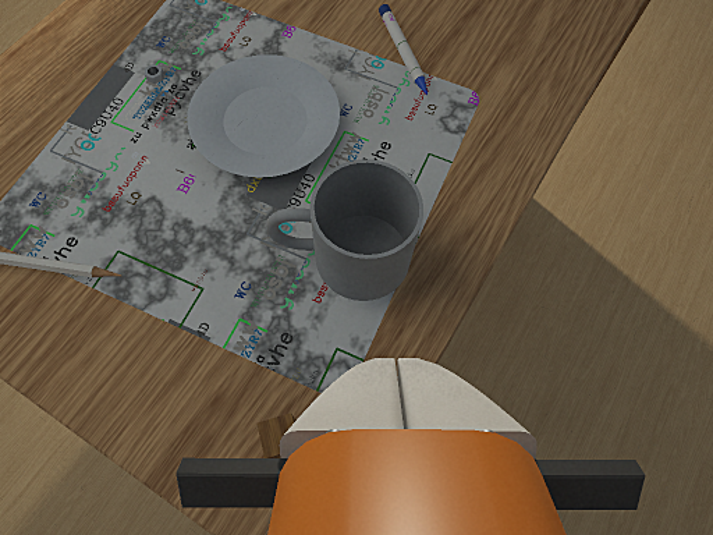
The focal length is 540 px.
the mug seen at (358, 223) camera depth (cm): 47.8
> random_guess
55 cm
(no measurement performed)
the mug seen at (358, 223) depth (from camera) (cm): 47.8
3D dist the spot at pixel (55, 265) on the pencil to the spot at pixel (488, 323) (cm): 93
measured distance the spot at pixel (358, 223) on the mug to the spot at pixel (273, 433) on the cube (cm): 19.3
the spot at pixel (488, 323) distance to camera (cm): 119.5
